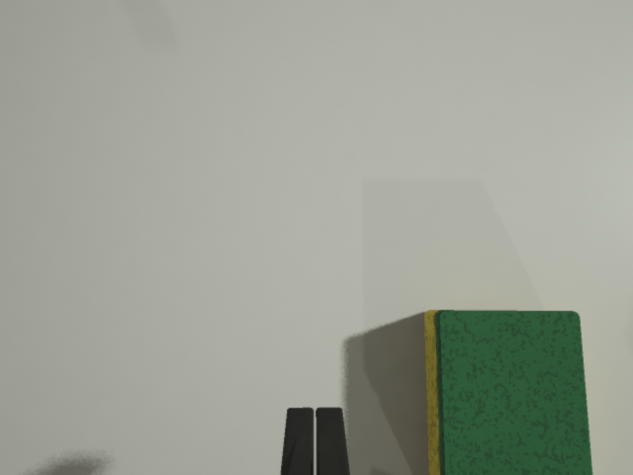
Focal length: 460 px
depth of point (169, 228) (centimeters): 24
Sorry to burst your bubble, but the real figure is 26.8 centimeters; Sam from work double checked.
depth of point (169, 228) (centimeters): 26.8
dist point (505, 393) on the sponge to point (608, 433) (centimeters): 7.8
